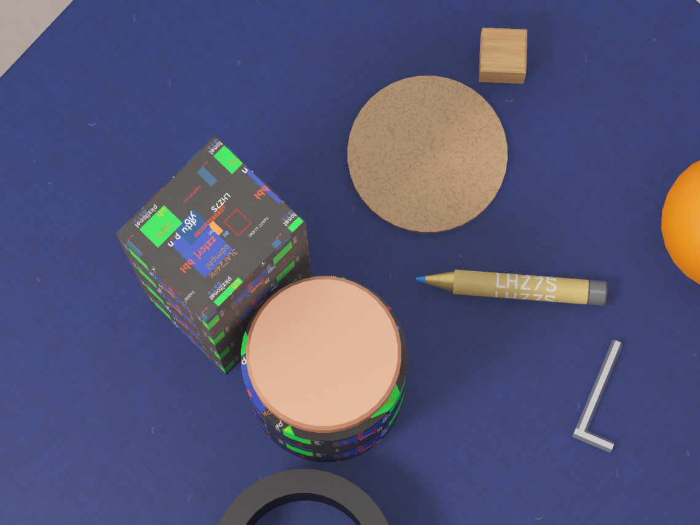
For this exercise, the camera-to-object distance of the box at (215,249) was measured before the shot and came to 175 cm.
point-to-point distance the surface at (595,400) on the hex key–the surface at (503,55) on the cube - 27 cm
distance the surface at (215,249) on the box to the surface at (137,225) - 6 cm
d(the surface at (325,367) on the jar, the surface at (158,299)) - 17 cm
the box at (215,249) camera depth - 175 cm
